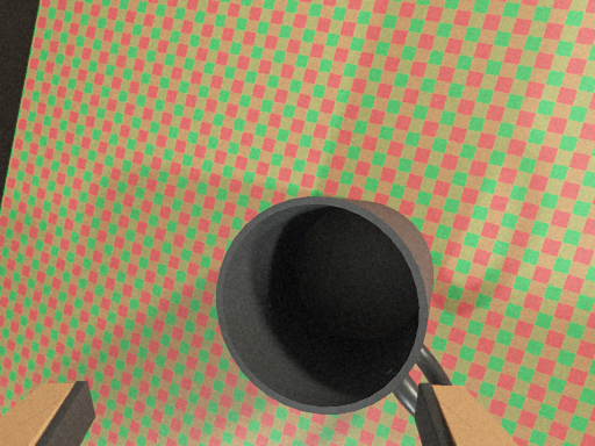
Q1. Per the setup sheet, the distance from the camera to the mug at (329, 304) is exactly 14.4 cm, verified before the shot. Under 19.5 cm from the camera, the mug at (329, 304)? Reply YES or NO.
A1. YES

